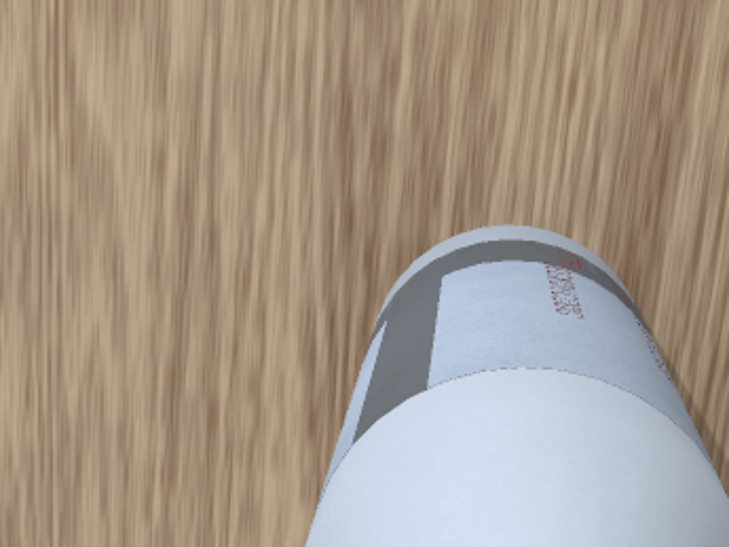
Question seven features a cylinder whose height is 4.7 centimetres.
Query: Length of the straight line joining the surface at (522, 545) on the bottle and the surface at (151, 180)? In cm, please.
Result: 15 centimetres
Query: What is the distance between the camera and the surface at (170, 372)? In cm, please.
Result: 26.1 centimetres
